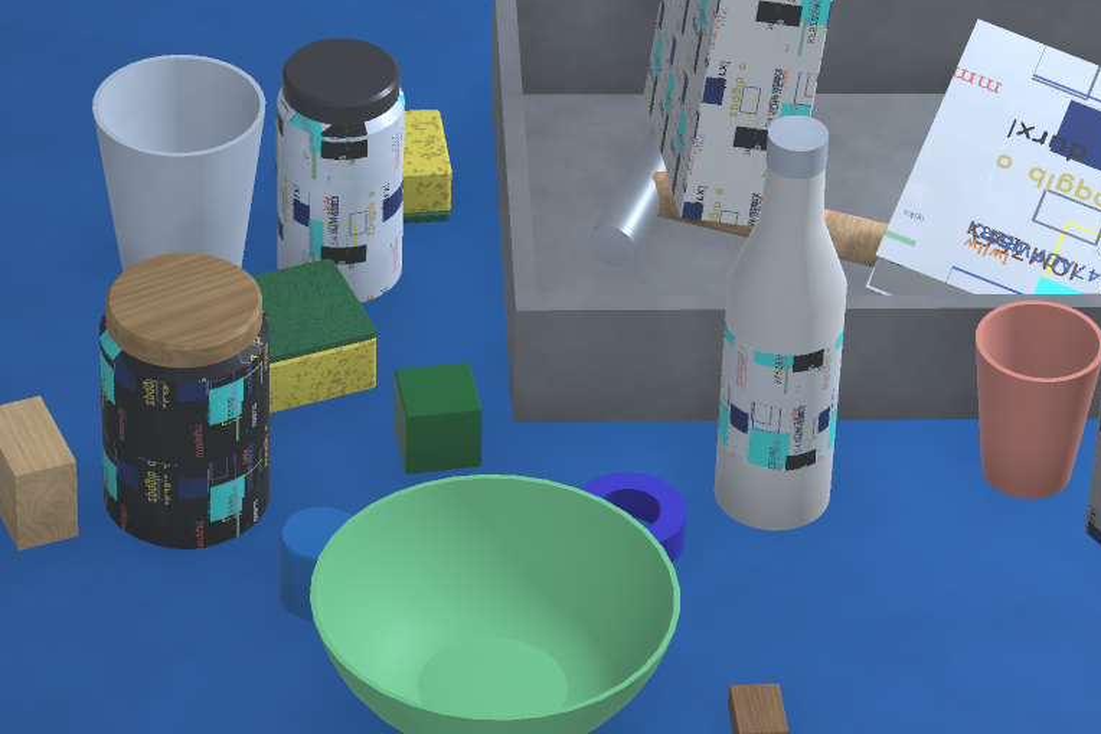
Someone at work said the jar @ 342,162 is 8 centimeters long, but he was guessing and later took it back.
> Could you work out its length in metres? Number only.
0.13
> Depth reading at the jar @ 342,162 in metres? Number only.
2.75
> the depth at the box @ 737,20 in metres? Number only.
2.71
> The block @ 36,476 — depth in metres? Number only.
2.62
